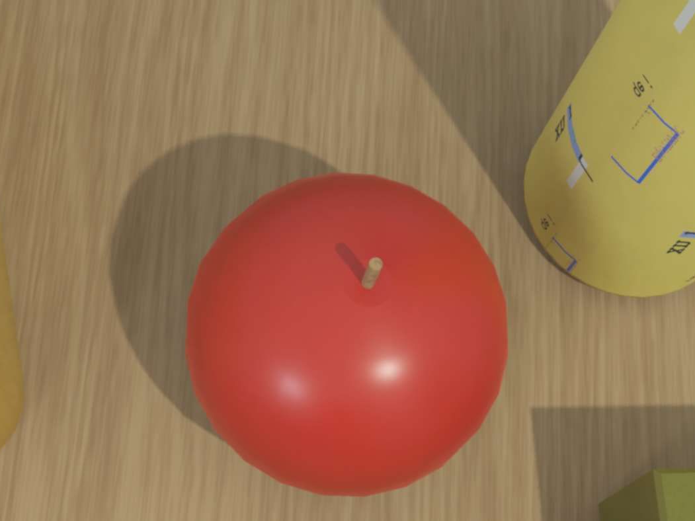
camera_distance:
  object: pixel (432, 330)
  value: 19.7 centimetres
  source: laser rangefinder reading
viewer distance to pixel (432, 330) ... 19.7 centimetres
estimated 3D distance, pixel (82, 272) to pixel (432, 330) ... 7.5 centimetres
